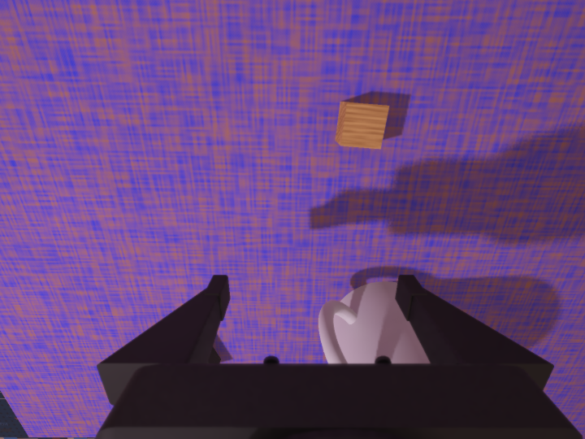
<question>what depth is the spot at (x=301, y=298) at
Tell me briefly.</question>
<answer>About 24 centimeters from the camera.</answer>
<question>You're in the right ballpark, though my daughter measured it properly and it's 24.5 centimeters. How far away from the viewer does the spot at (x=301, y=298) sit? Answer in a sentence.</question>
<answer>It's 24.5 centimeters away.</answer>
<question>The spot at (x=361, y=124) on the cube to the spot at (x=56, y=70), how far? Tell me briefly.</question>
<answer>Straight line: 19.1 centimeters.</answer>
